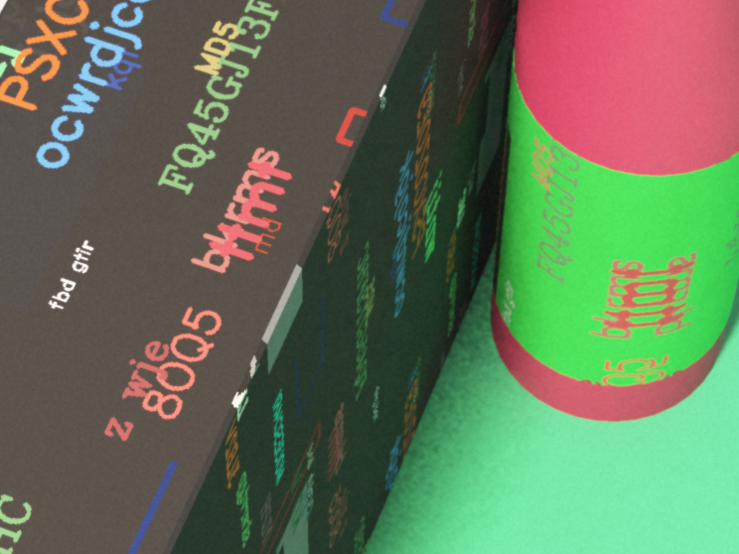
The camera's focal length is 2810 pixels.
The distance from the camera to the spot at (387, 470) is 53 centimetres.
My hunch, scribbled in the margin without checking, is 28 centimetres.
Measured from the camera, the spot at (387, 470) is 53 centimetres away.
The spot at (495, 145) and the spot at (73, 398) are 17 centimetres apart.
